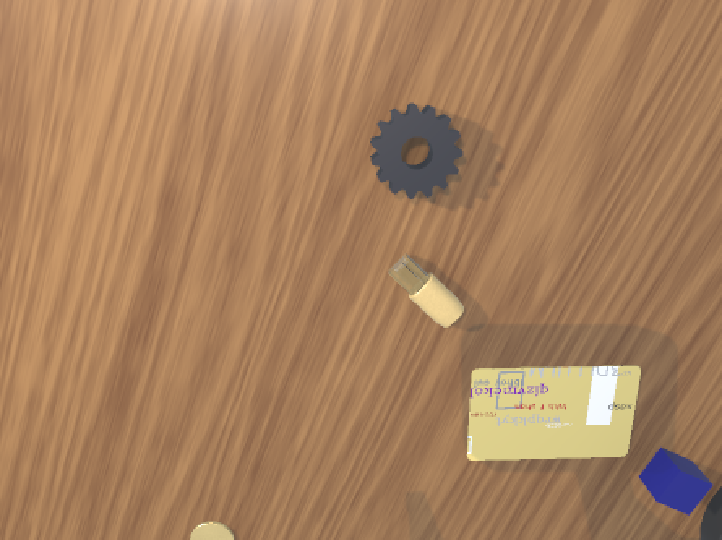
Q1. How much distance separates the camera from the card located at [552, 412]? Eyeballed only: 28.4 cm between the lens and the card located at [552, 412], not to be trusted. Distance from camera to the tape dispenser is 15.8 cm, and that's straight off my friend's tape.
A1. 31.5 cm

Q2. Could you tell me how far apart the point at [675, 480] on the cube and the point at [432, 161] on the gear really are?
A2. 20.4 cm

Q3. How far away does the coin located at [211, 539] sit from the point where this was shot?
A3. 33.4 cm

